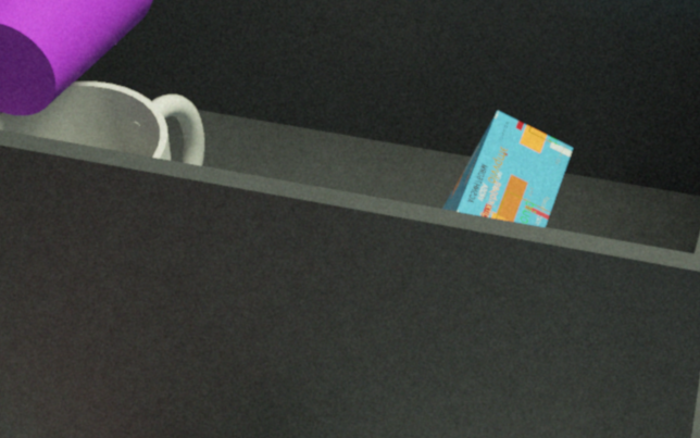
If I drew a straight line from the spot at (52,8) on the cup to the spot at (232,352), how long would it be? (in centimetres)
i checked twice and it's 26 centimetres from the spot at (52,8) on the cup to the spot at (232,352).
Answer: 26
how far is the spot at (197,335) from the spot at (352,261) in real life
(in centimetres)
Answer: 9.3
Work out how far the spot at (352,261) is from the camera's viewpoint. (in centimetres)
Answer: 75
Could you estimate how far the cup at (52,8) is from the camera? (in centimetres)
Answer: 98.1
